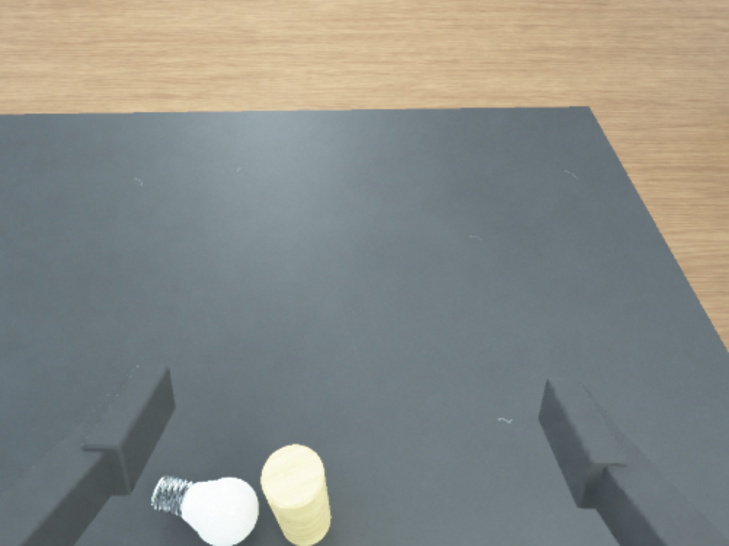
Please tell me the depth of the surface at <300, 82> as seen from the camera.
Relative to the camera, the surface at <300, 82> sits at a depth of 1754 mm.

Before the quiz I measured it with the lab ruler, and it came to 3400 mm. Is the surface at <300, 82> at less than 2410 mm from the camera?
Nope

